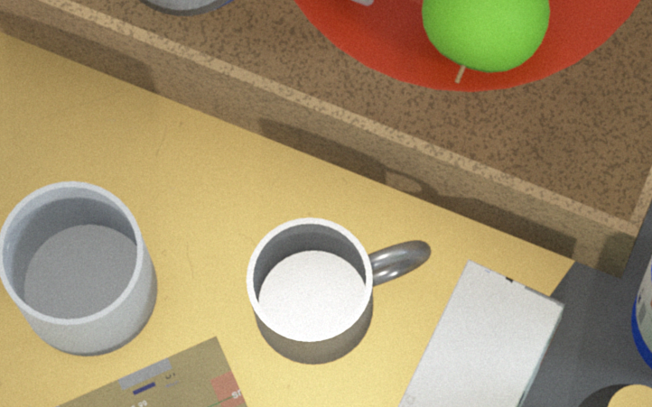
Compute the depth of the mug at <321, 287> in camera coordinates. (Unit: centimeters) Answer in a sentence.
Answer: The range from the camera to the mug at <321, 287> is 181 cm.
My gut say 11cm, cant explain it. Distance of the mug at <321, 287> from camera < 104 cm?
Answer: No
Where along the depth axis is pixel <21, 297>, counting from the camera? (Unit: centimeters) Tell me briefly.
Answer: The z-distance from the camera to pixel <21, 297> is 178 cm.
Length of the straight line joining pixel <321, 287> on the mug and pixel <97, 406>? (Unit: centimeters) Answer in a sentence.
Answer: The Euclidean distance from pixel <321, 287> on the mug to pixel <97, 406> measures 14 cm.
